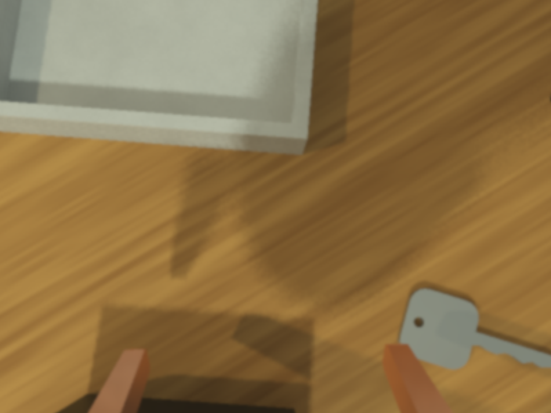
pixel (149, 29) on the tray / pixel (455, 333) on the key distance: 176 millimeters
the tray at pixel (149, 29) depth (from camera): 172 millimeters
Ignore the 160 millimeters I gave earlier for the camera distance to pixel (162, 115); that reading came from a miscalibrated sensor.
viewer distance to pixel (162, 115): 149 millimeters
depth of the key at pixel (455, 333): 151 millimeters
